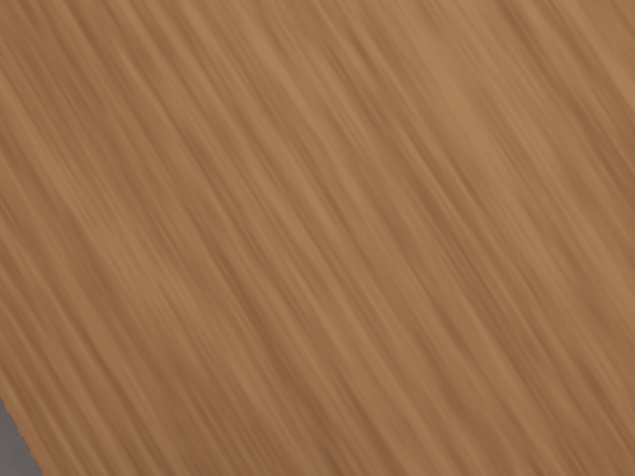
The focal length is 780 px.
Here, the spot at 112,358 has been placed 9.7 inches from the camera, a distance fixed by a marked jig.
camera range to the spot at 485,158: 10 inches.
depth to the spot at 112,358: 9.7 inches.
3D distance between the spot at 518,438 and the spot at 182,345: 4.3 inches.
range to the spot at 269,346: 9.8 inches.
